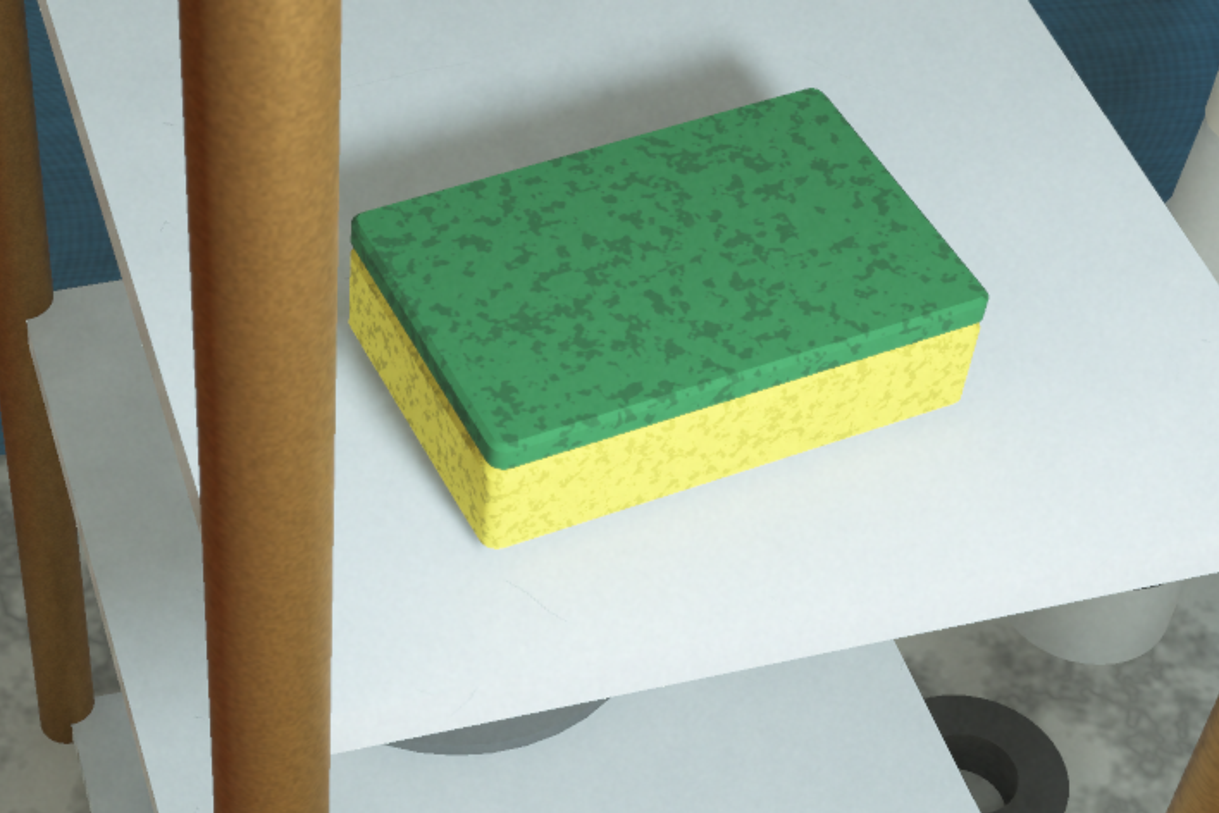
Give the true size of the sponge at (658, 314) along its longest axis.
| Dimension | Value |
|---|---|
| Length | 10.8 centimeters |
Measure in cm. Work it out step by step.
Actual size = 10.8 cm, as given
There's nothing to calculate: the length is 10.8 cm.
